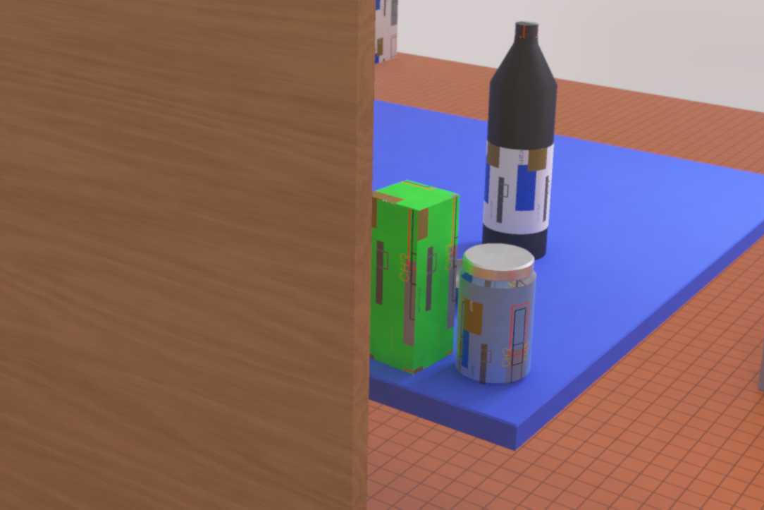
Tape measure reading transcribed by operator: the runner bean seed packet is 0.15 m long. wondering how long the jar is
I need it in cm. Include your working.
Depth ≈ 123.4 cm
Opposite edges: (490, 384), (499, 244)
Size in the image = √((499 - 490)² + (384 - 244)²) = 140 px
Focal length ≈ 1180 px
Actual size = depth × size in the image / focal length = 123.4 × 140 / 1180 = 14.6 cm
